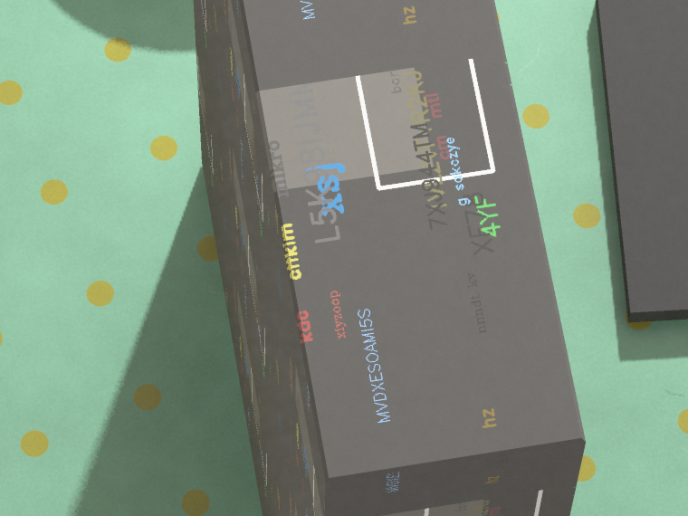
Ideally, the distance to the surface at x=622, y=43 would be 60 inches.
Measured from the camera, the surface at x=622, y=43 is 45 inches away.
